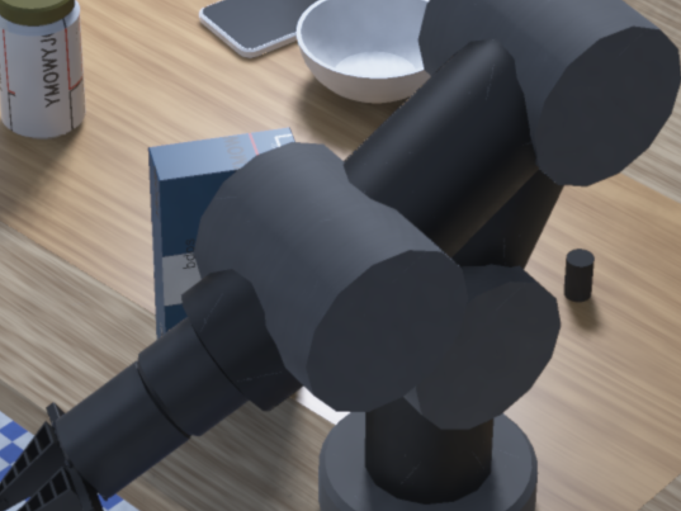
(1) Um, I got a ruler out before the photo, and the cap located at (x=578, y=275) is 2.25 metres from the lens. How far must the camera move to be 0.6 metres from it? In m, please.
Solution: 1.65
